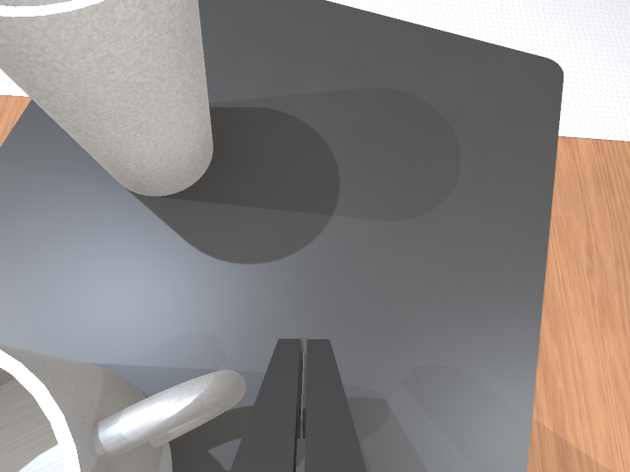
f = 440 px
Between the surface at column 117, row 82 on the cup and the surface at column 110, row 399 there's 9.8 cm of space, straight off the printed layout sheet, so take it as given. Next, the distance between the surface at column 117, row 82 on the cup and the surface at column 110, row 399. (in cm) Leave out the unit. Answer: 9.8
